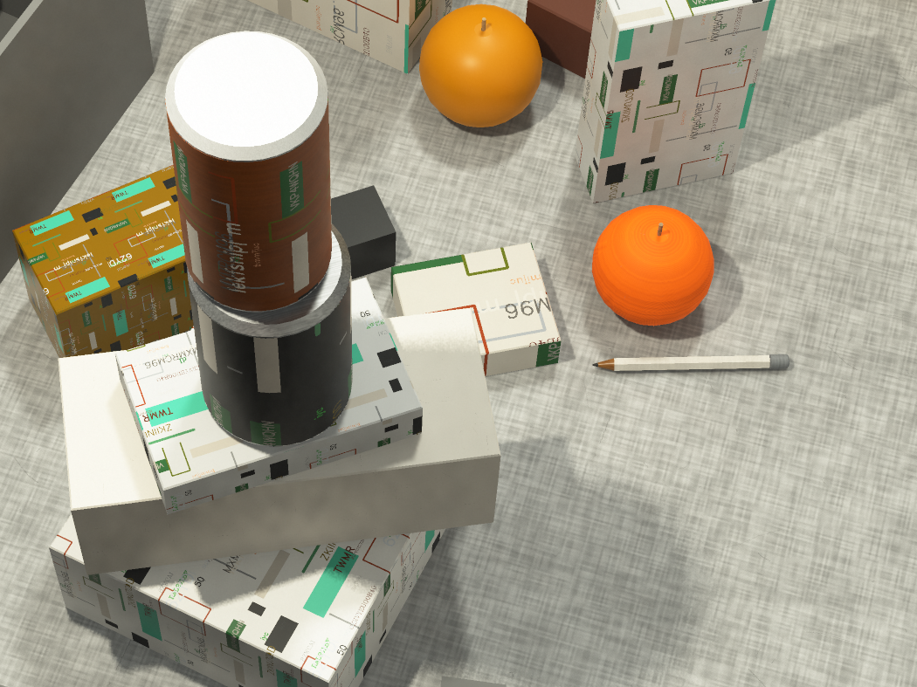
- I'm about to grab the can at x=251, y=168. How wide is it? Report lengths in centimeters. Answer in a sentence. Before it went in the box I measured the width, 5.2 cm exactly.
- The width across the can at x=251, y=168 works out to 5.2 centimeters.
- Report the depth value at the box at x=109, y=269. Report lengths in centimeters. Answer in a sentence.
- The camera sees the box at x=109, y=269 at a depth of 101.6 centimeters.
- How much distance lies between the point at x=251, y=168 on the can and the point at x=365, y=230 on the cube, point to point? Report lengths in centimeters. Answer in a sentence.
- From the point at x=251, y=168 on the can to the point at x=365, y=230 on the cube it is 34.9 centimeters.
